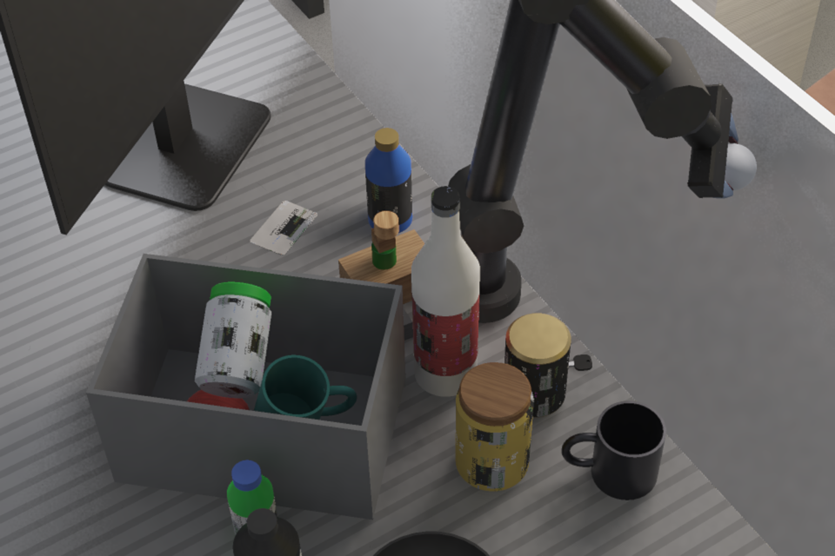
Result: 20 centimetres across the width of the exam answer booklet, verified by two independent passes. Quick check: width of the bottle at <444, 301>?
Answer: That'd be about 7 centimetres.
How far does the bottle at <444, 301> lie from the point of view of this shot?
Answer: Somewhere near 156 centimetres.
